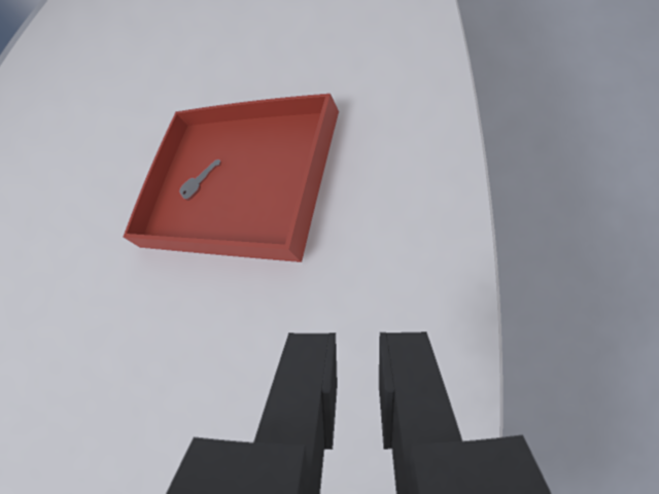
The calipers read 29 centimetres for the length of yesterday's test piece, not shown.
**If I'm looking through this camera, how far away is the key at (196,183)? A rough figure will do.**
35 centimetres.

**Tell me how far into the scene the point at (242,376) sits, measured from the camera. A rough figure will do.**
27 centimetres.

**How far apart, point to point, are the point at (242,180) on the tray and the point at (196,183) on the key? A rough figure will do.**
5 centimetres.

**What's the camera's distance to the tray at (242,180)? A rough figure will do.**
34 centimetres.

